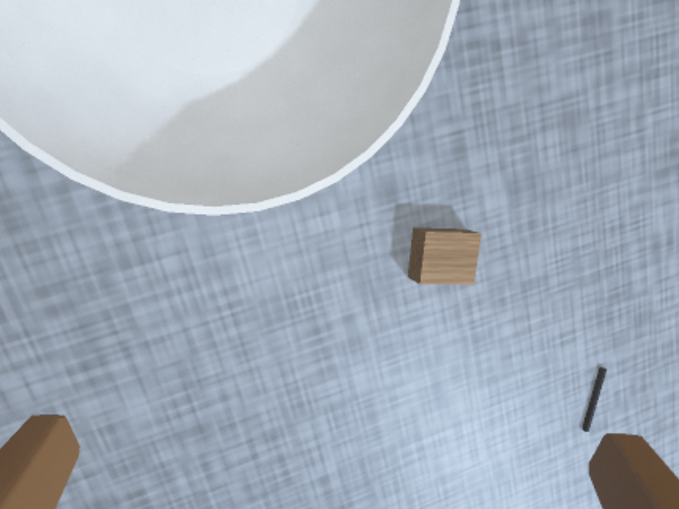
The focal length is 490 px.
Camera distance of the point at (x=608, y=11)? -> I'd say 257 millimetres.
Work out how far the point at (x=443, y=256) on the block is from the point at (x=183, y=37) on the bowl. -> Straight line: 147 millimetres.
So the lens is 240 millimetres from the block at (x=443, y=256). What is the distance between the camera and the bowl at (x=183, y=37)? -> The depth is 199 millimetres.
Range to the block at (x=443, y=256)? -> The answer is 240 millimetres.
